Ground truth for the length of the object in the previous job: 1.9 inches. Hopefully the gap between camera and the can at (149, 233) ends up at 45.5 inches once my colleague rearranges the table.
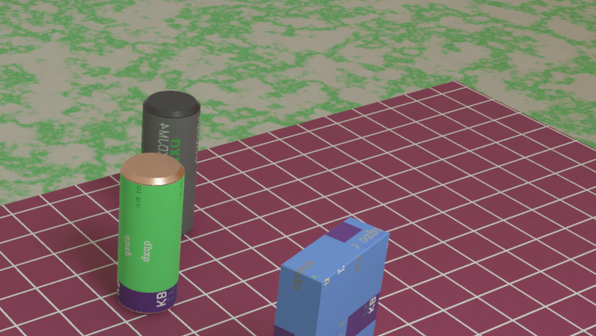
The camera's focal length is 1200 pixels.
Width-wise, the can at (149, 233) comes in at 2 inches.
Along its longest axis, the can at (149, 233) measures 5.5 inches.
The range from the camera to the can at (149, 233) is 38.9 inches.
